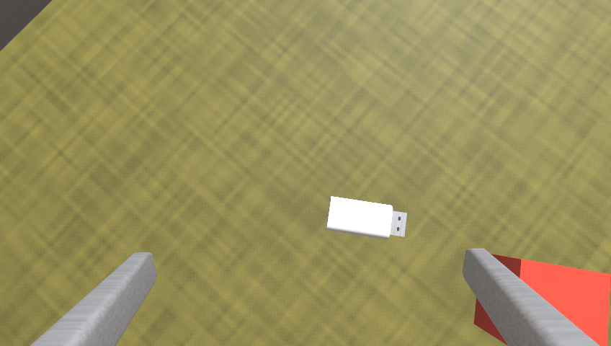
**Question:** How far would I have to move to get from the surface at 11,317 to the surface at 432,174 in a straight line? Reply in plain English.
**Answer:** 26.9 centimetres or so.

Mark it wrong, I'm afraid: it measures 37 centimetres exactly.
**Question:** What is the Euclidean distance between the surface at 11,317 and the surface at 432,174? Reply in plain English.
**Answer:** According to the information above, 37 centimetres.

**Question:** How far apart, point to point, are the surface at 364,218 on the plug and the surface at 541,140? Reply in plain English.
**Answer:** Straight line: 16.7 centimetres.

